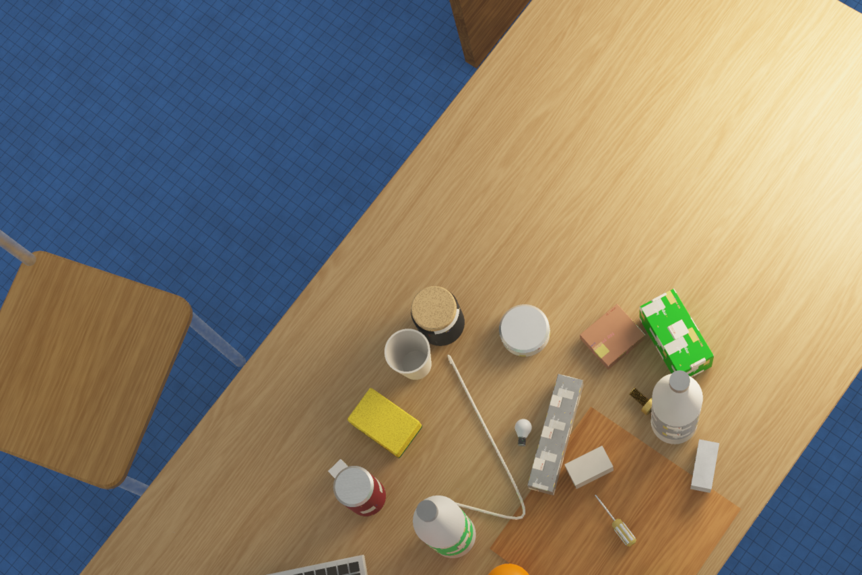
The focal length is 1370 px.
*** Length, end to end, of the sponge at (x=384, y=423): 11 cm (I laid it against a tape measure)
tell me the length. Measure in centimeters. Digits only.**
11

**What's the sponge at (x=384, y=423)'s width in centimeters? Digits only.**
7

